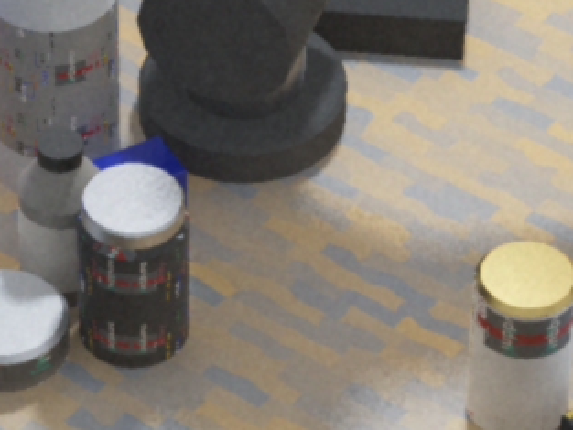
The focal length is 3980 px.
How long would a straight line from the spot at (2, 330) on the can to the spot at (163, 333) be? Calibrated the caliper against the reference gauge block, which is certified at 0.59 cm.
10 cm

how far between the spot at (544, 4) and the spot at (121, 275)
48 cm

